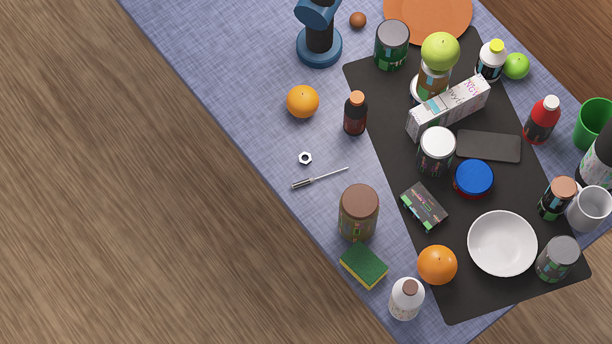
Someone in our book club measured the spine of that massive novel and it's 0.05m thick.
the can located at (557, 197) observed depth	1.9m
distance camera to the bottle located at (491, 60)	2.06m
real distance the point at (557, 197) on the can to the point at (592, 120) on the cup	0.27m
